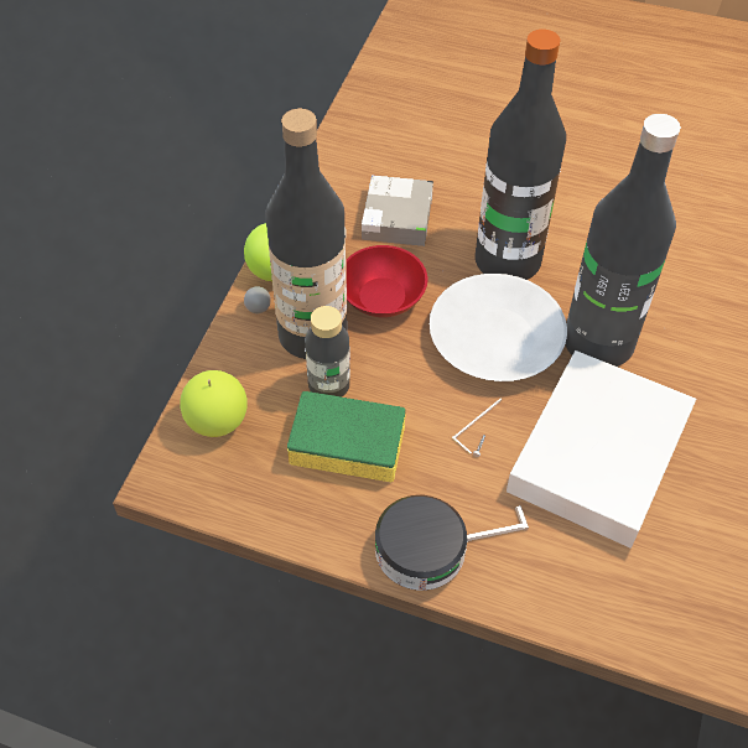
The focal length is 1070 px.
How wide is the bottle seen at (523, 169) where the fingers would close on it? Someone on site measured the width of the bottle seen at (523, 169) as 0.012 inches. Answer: That 0.012 inches doesn't fit this picture. I'd estimate 2.8 inches.
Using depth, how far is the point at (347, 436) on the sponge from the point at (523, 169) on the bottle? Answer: ~12.5 inches
